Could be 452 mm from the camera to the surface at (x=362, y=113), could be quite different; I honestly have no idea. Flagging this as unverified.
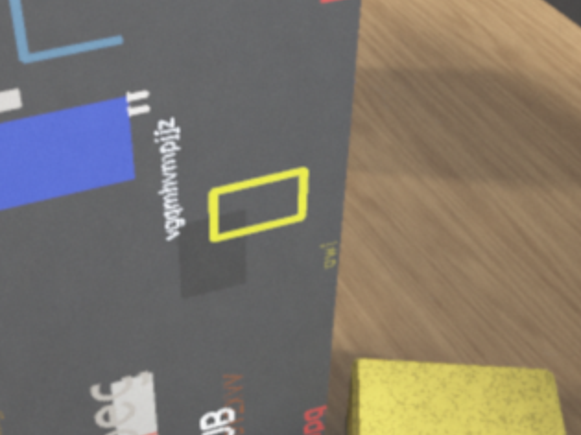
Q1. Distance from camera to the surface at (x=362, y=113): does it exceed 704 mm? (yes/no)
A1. No.

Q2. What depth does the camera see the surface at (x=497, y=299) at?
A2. 386 mm.

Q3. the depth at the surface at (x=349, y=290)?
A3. 386 mm.

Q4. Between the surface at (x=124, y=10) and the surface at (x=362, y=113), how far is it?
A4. 273 mm.

